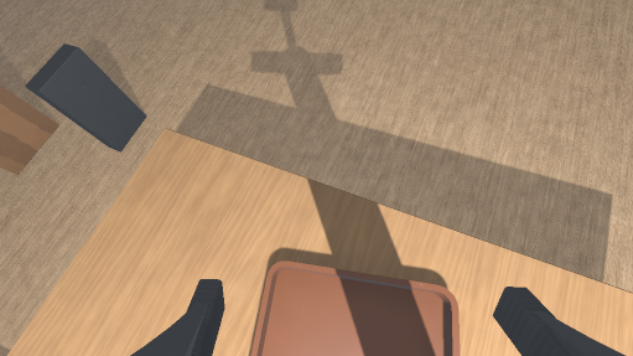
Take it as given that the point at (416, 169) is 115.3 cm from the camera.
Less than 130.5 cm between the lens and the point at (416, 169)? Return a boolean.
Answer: true
